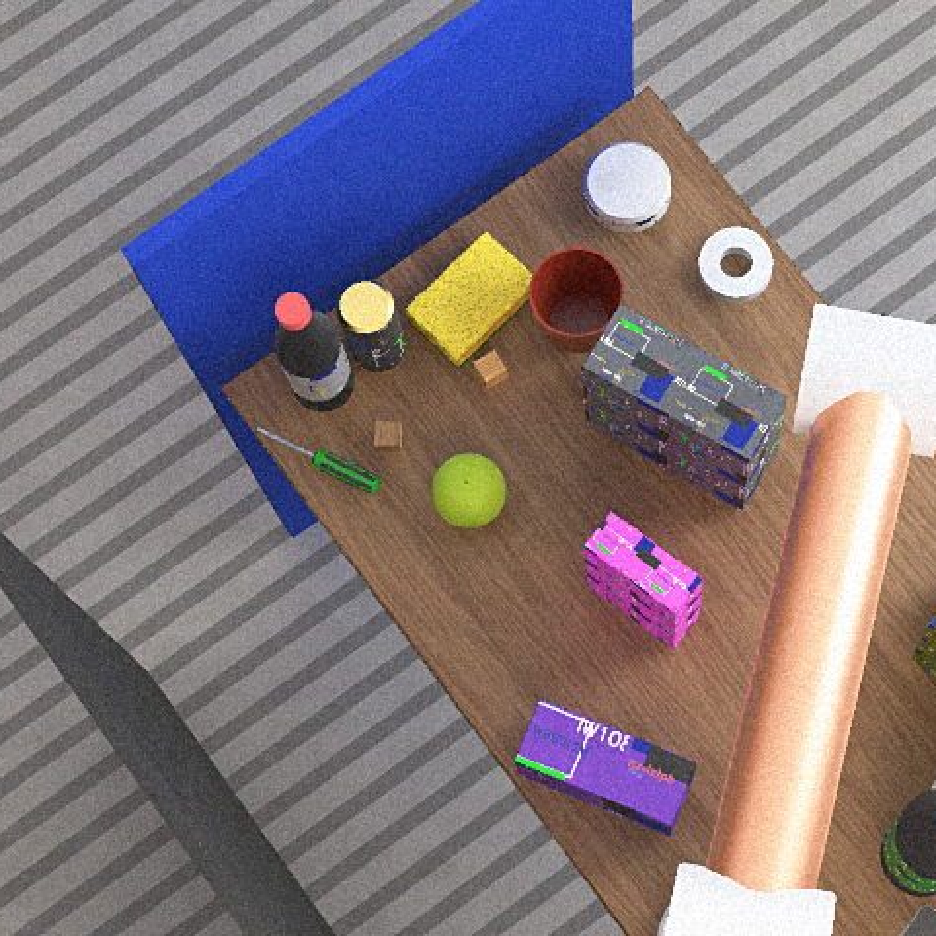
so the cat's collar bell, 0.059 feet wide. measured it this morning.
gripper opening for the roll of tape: 0.2 feet.
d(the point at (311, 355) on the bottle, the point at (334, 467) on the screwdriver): 0.5 feet.
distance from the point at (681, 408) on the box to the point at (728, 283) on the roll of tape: 0.8 feet.
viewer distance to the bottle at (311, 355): 7.8 feet.
